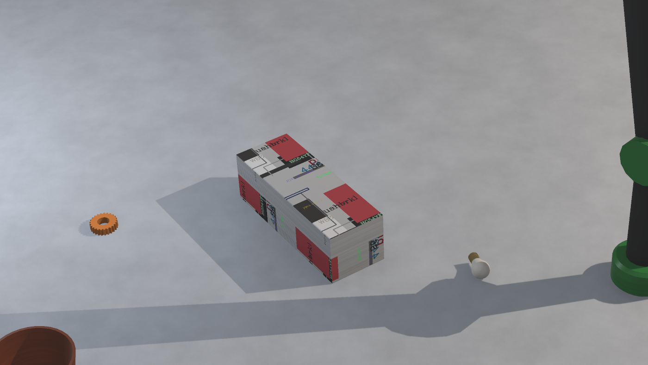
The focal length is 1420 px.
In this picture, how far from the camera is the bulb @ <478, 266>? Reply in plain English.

The distance from the camera to the bulb @ <478, 266> is 1.61 m.

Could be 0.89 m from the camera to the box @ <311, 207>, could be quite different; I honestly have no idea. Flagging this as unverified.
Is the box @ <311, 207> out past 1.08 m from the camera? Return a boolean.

True

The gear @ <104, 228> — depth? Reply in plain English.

Seen from the camera, the gear @ <104, 228> lies at a depth of 1.71 m.

